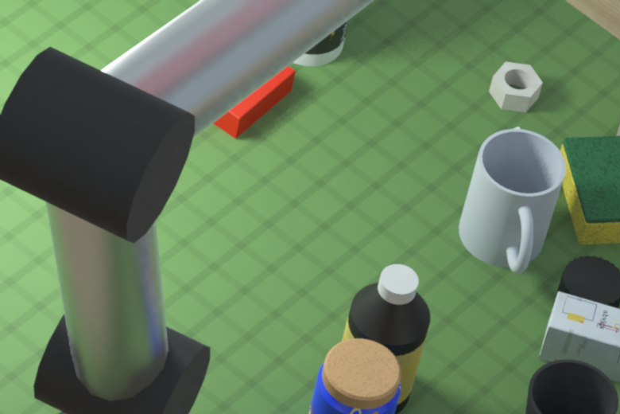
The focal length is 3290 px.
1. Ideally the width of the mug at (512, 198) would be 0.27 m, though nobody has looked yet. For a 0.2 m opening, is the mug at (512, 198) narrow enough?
yes
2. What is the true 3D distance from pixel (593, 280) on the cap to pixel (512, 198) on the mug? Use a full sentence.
From pixel (593, 280) on the cap to pixel (512, 198) on the mug it is 0.1 m.
